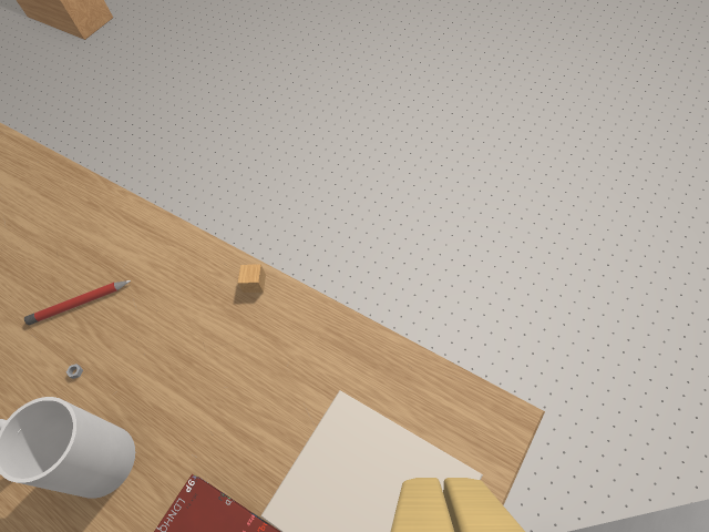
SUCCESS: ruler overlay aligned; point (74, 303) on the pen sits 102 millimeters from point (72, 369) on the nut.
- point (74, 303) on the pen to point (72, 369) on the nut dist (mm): 102
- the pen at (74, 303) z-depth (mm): 746
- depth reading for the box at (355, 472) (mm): 481
